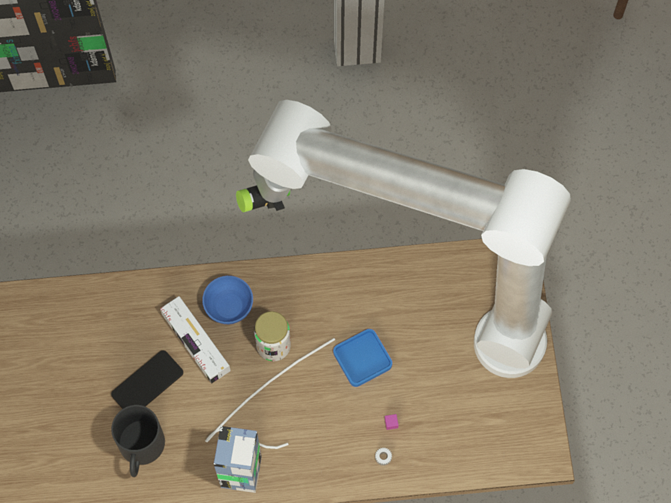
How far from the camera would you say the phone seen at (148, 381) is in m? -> 3.06 metres
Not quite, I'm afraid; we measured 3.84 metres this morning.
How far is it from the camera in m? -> 3.84 metres
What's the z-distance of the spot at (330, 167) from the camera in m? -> 3.36 metres
